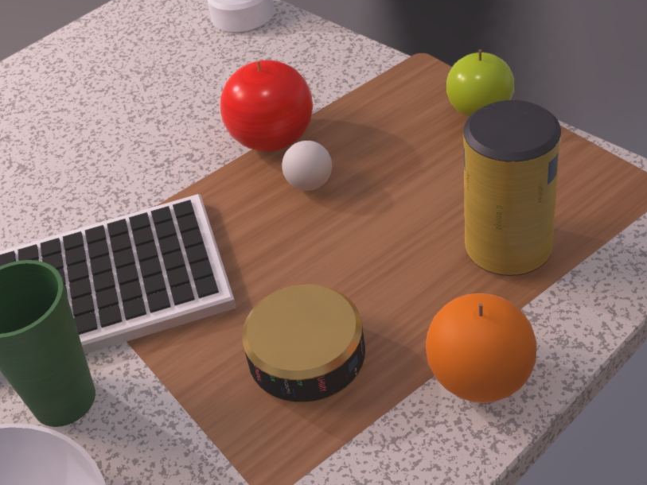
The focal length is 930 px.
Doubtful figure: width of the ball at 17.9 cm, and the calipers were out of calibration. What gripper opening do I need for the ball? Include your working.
Depth ~ 78.5 cm
Opposite edges: (289, 183), (324, 148)
Span in pixels = sqrt((324 - 289)**2 + (183 - 148)**2) = 49 px
True span = depth * span in pixels / focal length = 78.5 * 49 / 930 = 4.1 cm
